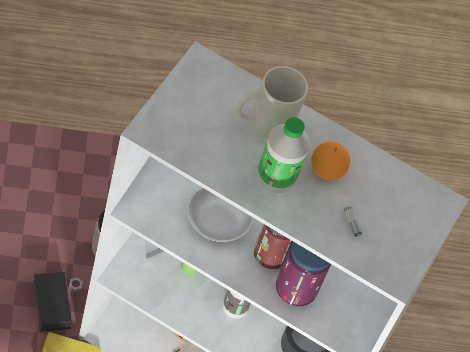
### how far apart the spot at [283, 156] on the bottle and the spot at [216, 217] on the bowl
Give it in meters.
0.35 metres

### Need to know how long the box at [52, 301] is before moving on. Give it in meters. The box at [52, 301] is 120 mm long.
0.12 metres

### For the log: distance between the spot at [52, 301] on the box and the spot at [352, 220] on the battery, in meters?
0.87 metres

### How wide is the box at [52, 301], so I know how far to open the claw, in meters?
0.07 metres

